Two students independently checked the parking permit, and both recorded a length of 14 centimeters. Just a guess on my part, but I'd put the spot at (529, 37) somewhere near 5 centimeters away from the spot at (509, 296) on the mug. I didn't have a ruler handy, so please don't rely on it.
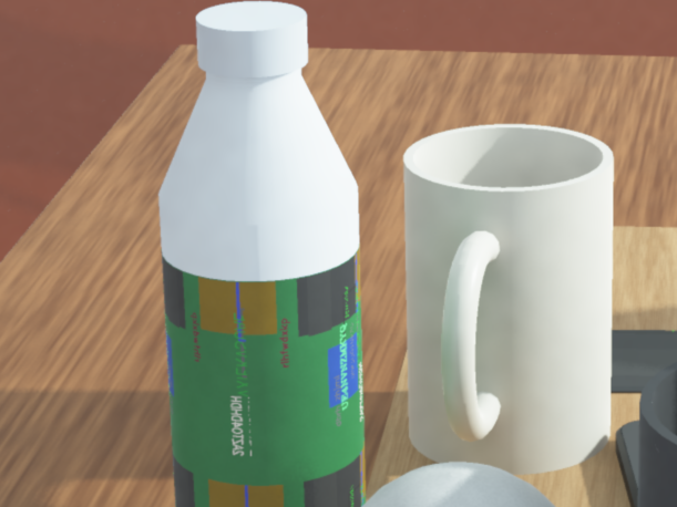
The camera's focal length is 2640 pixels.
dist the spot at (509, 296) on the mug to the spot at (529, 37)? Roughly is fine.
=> about 290 centimeters
